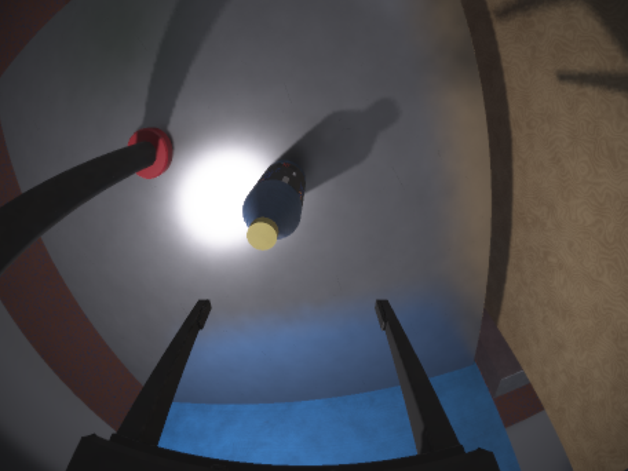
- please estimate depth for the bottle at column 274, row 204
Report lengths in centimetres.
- 29.3 cm.
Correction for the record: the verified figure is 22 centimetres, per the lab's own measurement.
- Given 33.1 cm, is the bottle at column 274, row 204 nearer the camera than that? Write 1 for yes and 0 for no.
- 1
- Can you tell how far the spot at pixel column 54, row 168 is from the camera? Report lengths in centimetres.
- 32.2 cm.
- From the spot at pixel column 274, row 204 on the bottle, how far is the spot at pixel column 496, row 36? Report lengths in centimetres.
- 45.1 cm.
